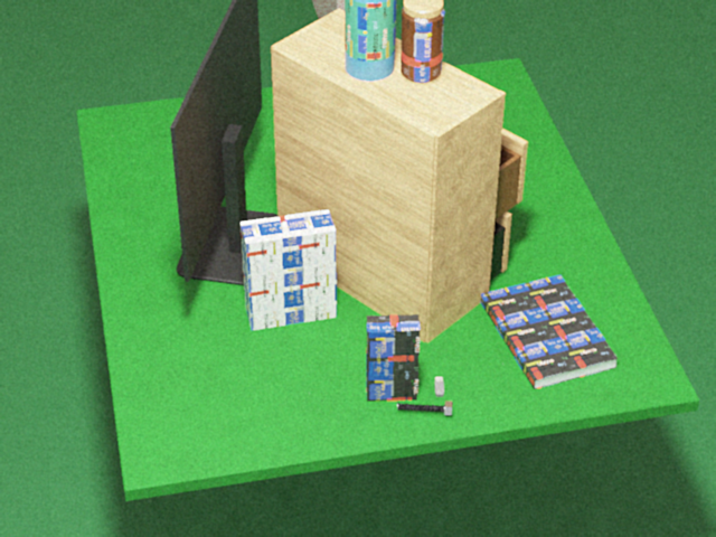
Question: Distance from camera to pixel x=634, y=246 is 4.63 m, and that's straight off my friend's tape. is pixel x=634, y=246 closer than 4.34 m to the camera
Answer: No

